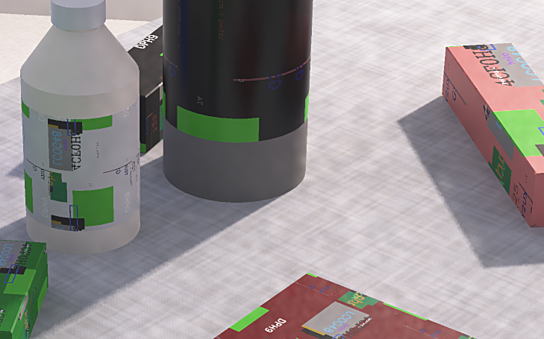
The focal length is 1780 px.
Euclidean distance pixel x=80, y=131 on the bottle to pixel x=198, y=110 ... 9.6 centimetres.
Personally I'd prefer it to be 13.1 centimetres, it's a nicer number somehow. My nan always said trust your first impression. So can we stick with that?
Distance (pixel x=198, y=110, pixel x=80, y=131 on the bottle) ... 9.6 centimetres.
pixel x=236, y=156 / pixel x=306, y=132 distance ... 5.4 centimetres.
